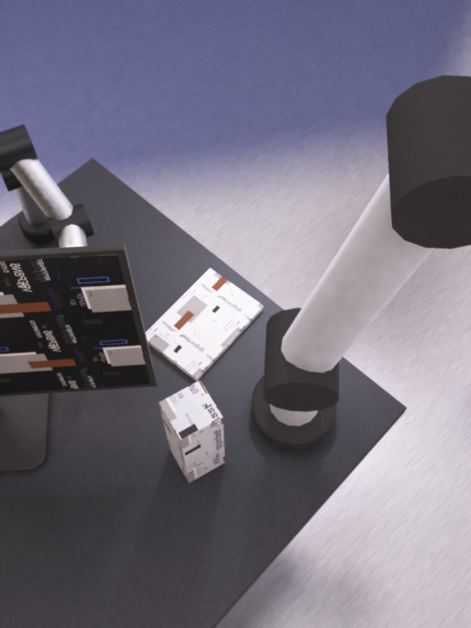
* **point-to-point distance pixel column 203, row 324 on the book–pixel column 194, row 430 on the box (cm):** 33.6
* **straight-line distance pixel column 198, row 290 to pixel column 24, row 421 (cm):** 38.5
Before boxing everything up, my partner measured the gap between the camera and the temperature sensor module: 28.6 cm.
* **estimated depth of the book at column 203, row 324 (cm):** 131.3
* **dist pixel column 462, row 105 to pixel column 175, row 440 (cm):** 63.2
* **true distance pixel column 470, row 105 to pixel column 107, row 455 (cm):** 81.9
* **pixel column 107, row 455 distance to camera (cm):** 120.8
